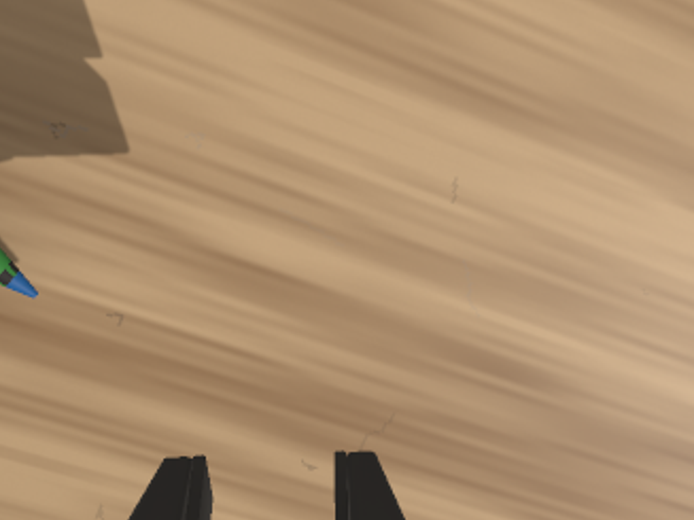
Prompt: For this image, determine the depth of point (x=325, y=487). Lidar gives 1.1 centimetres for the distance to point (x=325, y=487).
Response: It looks closer to 21.9 centimetres, so I'd double-check that 1.1 centimetres.

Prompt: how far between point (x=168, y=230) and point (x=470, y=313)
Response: 7.1 centimetres

